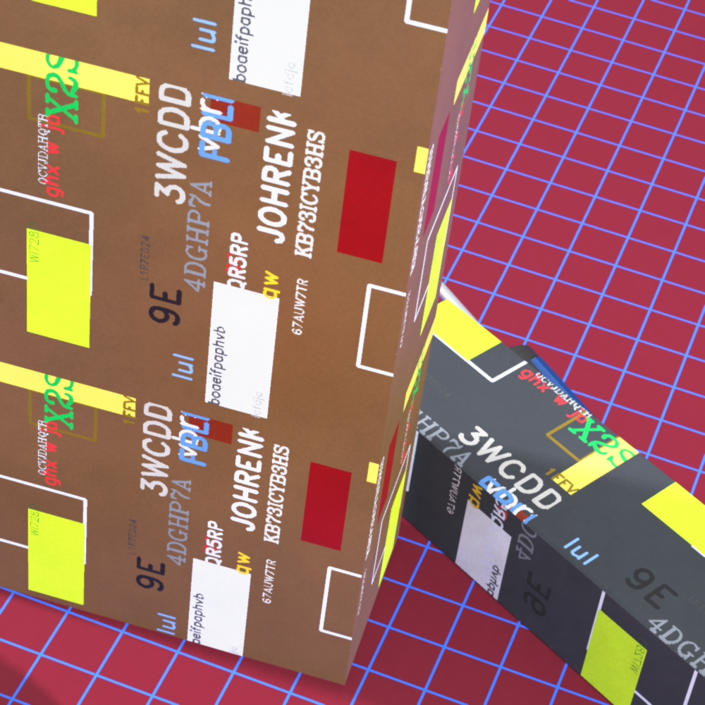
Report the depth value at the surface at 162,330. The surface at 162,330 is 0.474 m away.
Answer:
It's 0.474 m away.
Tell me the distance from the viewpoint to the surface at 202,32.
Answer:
Depth: 0.418 m.
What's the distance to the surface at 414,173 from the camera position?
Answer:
Depth: 0.426 m.
